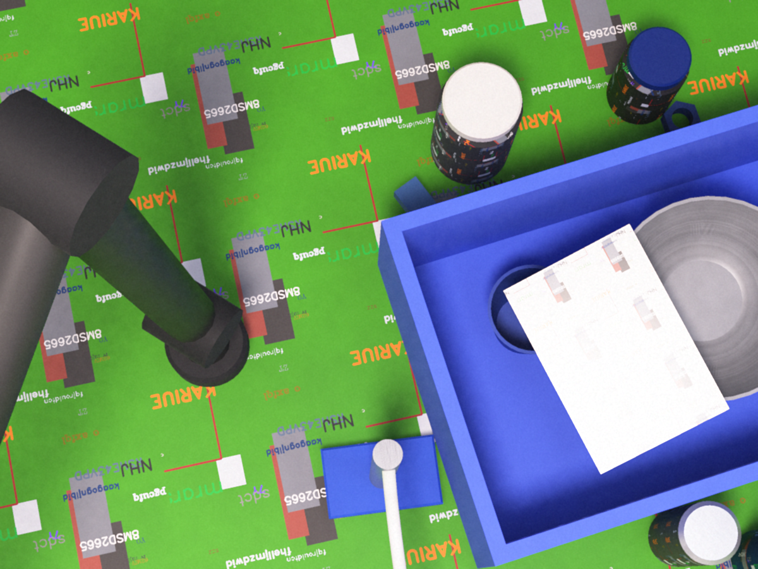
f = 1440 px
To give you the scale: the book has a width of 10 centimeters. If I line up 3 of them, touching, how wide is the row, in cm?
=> 30 cm
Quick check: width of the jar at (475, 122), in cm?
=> 6 cm
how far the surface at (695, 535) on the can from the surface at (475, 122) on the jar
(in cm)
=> 33 cm
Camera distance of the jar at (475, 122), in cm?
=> 104 cm
